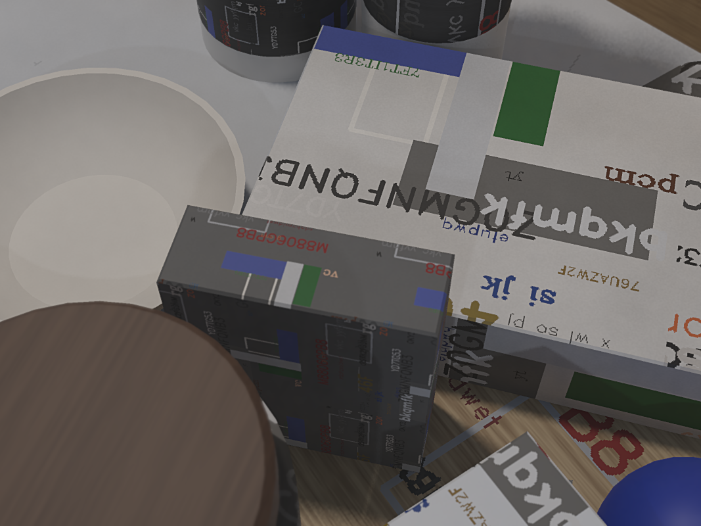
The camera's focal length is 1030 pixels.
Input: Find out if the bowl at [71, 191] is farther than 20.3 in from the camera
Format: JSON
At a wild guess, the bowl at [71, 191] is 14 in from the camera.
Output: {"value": false}
